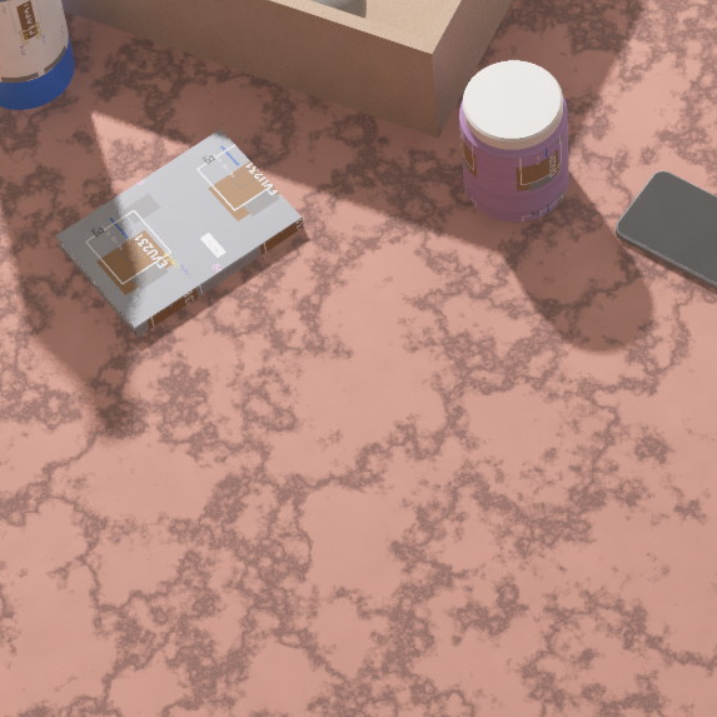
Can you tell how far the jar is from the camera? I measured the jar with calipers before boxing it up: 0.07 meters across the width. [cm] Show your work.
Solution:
True span: about 7.0 cm (your figure)
Edge pixels: (461, 142), (567, 140)
Apparent span = sqrt((567 - 461)^2 + (142 - 140)^2) = 106 px
Focal length: about 3400 px
Depth = focal length * true span / apparent span = 3400 * 7.0 / 106 = 224.5 cm
